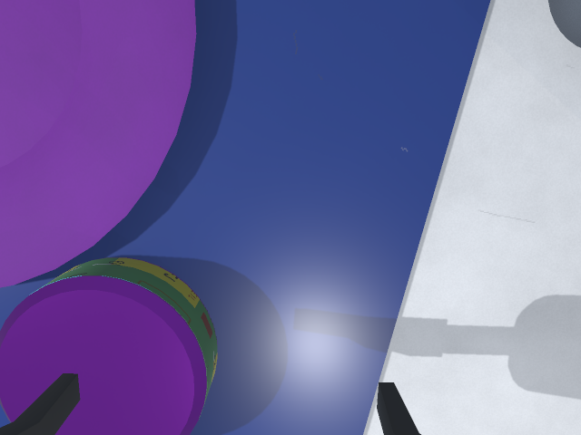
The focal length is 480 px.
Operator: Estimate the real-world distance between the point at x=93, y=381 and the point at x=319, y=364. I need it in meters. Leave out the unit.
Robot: 0.096
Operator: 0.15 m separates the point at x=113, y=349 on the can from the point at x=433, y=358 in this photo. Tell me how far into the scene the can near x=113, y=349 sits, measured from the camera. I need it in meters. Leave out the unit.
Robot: 0.194
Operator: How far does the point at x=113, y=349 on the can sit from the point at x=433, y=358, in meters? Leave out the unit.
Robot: 0.15
